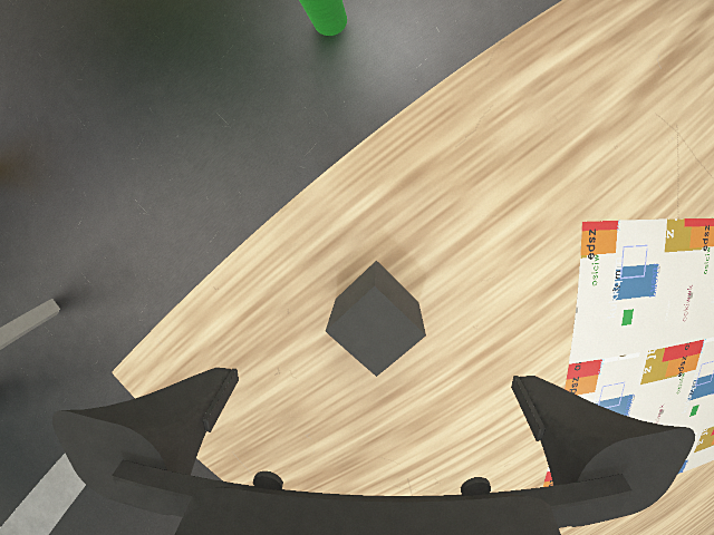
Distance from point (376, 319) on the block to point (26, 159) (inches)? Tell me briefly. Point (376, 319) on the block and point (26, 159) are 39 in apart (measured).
Straight line: 39 in.
